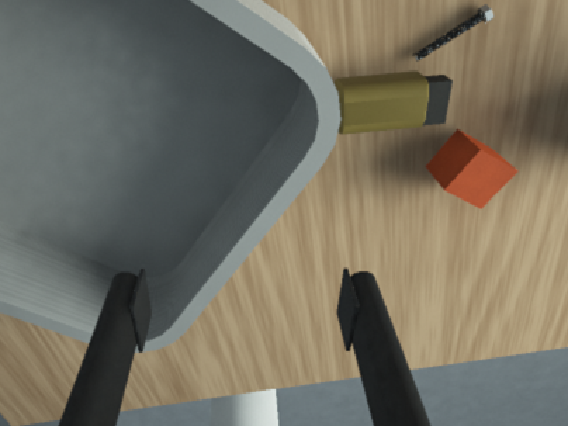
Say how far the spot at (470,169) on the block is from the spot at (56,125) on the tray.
185 mm.
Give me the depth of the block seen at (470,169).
196 mm.
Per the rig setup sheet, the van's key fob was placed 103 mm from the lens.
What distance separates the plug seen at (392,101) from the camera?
178 mm.
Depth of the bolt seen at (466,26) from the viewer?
179 mm.
